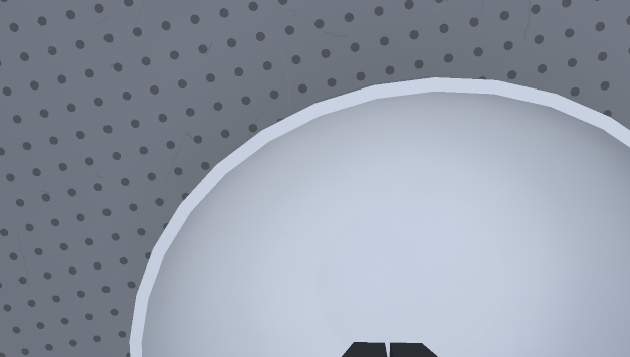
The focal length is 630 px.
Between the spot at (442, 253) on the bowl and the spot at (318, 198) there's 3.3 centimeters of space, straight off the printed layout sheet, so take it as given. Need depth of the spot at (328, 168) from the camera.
Approximately 13.9 centimeters.
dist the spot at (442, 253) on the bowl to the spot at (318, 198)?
3.3 centimeters.
